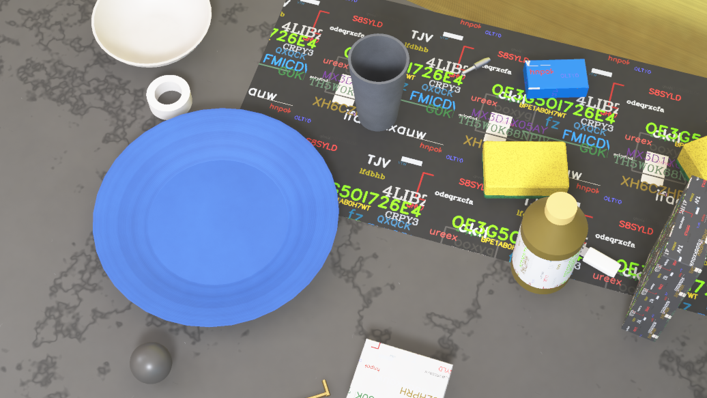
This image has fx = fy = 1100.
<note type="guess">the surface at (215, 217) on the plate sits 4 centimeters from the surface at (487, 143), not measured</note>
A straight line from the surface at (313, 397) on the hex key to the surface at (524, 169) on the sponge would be 34 centimeters long.
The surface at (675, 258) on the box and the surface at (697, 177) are 9 centimeters apart.
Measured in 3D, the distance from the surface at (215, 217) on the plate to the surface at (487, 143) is 31 centimeters.
